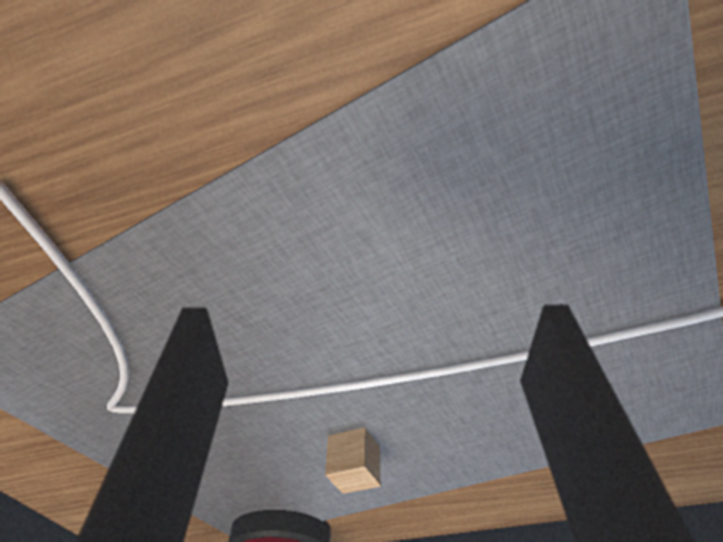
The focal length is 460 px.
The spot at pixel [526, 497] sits 37.7 cm from the camera.
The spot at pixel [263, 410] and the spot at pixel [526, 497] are 23.3 cm apart.
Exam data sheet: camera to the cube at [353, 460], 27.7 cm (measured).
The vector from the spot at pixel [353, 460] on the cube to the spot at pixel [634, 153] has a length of 21.7 cm.
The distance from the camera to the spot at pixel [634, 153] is 17.3 cm.
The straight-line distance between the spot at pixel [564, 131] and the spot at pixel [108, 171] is 17.5 cm.
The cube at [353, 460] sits 27.7 cm from the camera.
